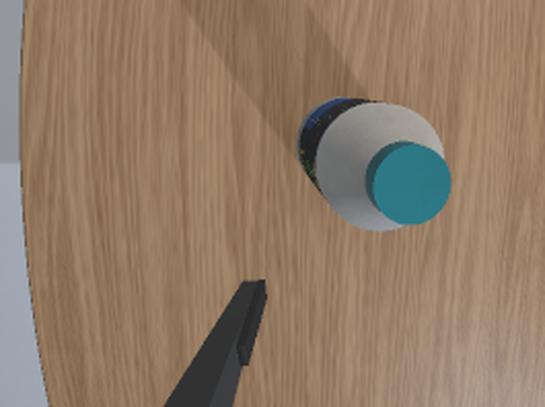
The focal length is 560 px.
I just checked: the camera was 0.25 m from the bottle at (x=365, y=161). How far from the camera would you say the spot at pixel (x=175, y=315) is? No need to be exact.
0.4 m
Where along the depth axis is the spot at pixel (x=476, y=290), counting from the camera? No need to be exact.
0.41 m
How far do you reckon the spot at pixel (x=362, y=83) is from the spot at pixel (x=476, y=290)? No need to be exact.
0.19 m
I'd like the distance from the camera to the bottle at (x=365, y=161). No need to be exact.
0.25 m
